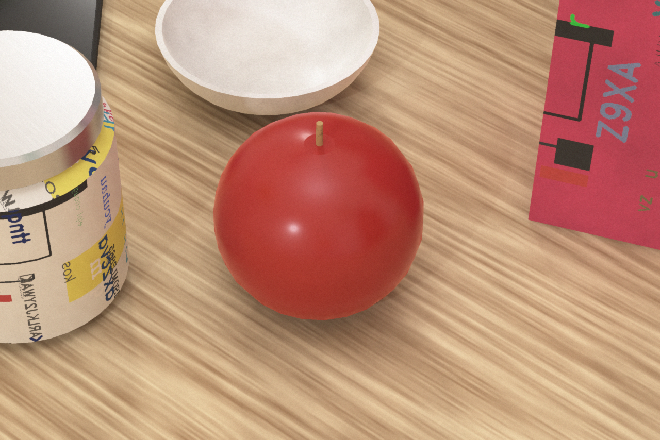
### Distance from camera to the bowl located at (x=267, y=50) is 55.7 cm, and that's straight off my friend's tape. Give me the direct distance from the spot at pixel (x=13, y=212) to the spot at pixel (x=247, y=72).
14.6 cm

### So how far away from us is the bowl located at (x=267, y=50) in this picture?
55.7 cm

